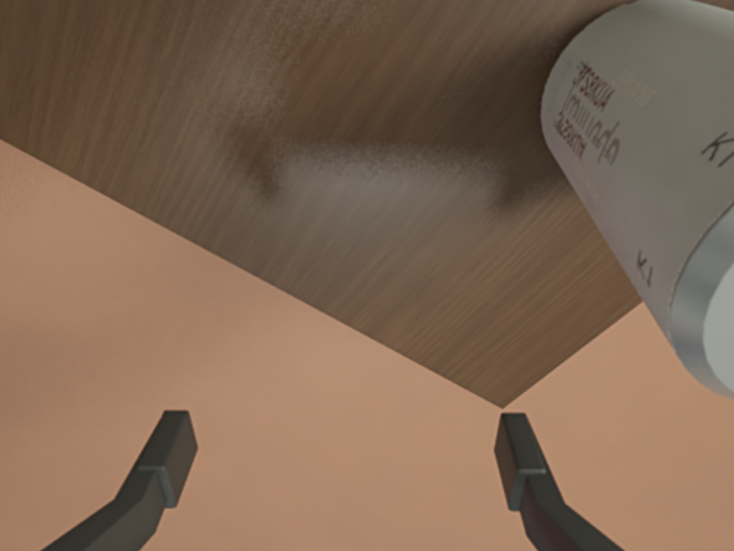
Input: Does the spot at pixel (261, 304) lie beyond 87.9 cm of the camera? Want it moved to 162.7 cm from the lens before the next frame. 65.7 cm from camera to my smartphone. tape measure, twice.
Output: no
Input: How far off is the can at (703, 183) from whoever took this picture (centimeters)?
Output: approximately 8.9 cm
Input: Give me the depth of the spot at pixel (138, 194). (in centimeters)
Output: approximately 22.3 cm
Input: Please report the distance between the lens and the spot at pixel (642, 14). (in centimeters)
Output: approximately 14.8 cm
